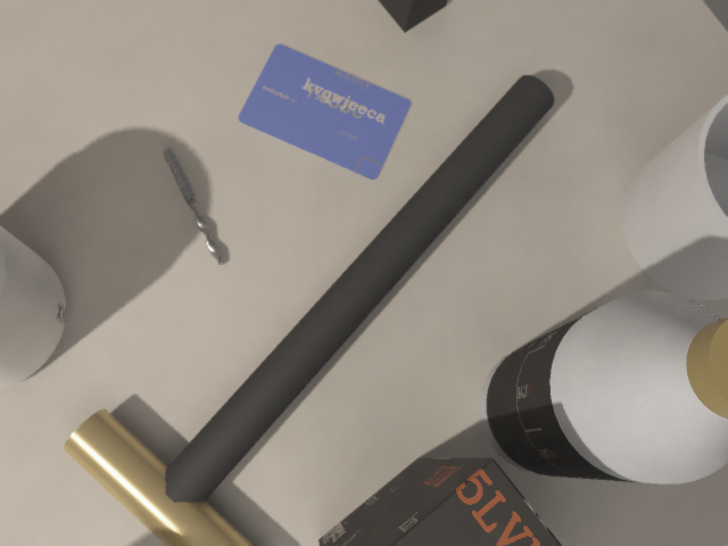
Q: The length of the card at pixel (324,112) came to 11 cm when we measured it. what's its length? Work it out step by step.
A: Actual size = 11.0 cm (as stated)
No estimate is needed, so the answer is 11.0 cm.
